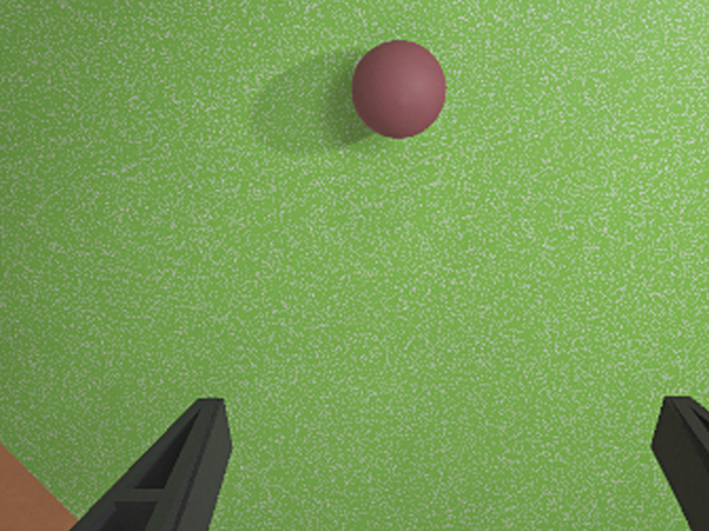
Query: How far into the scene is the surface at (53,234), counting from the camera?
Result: Roughly 44 centimeters
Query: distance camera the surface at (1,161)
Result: Roughly 41.3 centimeters
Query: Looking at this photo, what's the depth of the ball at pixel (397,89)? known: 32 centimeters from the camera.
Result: 32 centimeters
